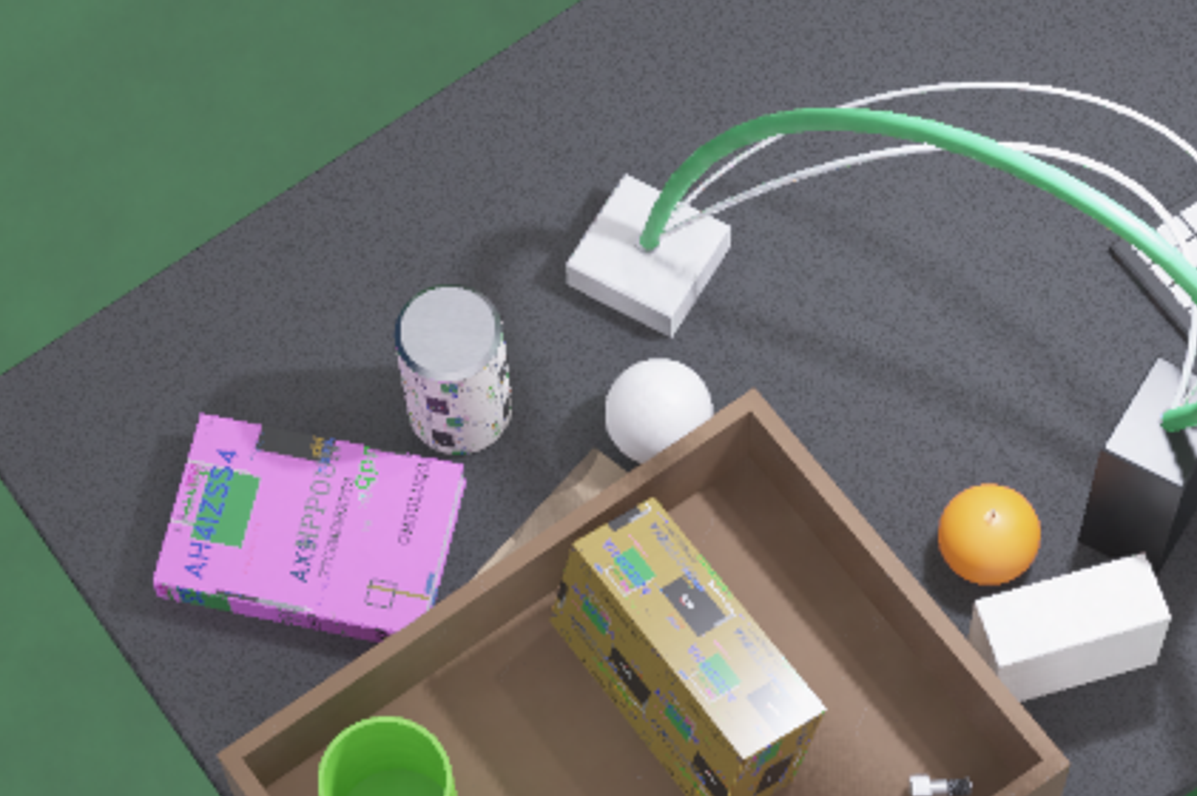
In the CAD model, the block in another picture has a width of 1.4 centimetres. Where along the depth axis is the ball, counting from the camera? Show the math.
Real size: about 6.5 cm
Edges: (608, 433), (696, 375)
Size in the image = sqrt((696 - 608)^2 + (433 - 375)^2) = 105 px
Focal length: about 3550 px
Depth = focal length * real size / size in the image = 3550 * 6.5 / 105 = 219.8 cm
